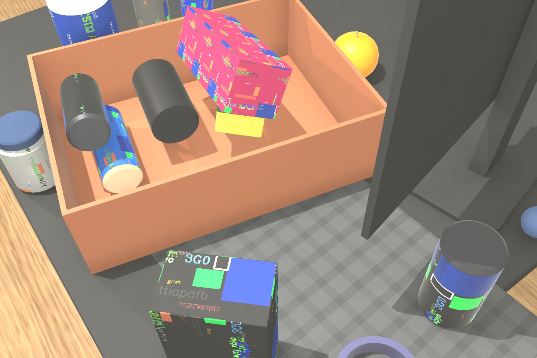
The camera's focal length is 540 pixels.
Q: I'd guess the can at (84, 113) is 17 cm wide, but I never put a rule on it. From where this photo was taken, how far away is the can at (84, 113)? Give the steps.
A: Physical span ≈ 5.1 cm
Edges: (63, 118), (104, 106)
Span in pixels = √((104 − 63)² + (118 − 106)²) = 43 px
Depth = focal length × physical span / span in pixels = 540 × 5.1 / 43 = 64.0 cm
